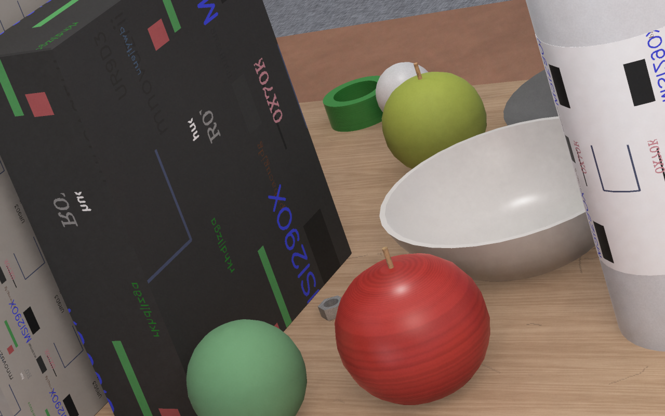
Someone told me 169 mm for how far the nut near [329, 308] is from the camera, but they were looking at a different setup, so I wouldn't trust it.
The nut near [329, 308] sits 852 mm from the camera.
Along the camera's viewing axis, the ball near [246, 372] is 736 mm out.
